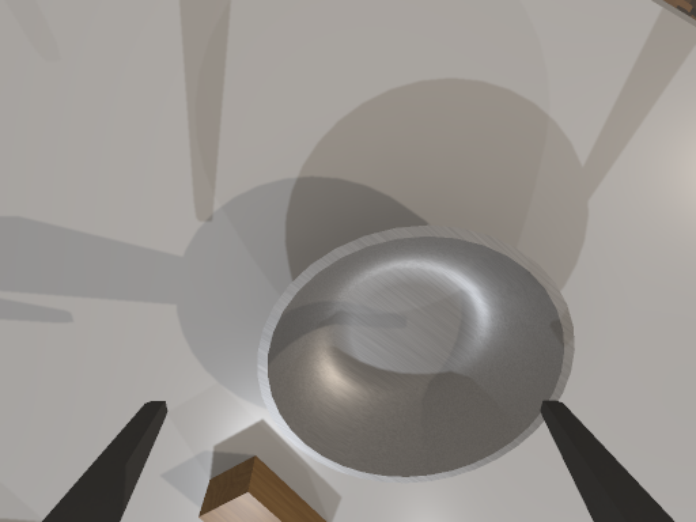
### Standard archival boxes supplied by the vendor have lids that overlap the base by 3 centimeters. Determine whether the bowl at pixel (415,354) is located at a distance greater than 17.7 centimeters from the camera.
No

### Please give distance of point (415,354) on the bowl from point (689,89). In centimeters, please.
11.3 centimeters

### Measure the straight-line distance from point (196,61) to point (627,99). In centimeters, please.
12 centimeters

